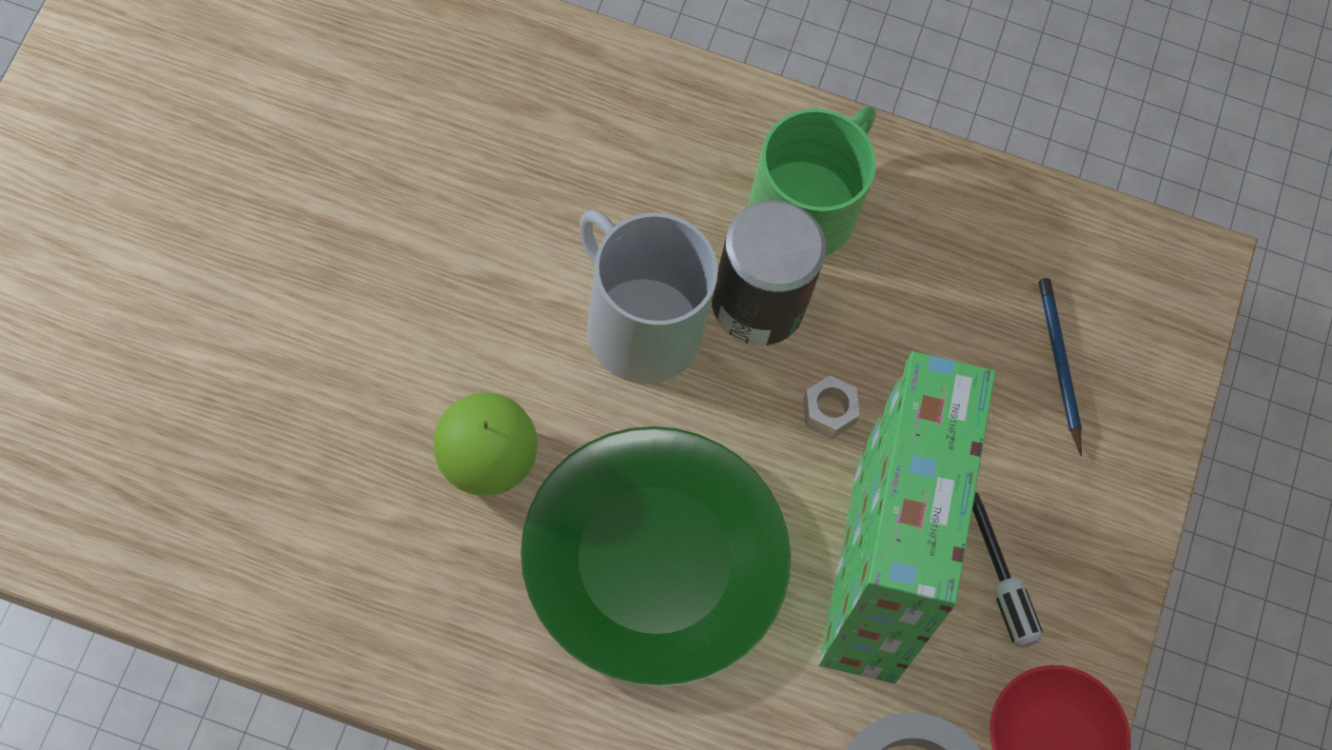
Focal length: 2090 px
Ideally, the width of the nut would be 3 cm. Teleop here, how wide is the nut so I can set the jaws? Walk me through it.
Distance ~ 157.9 cm
Edges: (805, 394), (856, 419)
Apparent span = sqrt((856 - 805)**2 + (419 - 394)**2) = 57 px
Real span = distance * apparent span / focal length = 157.9 * 57 / 2090 = 4.3 cm
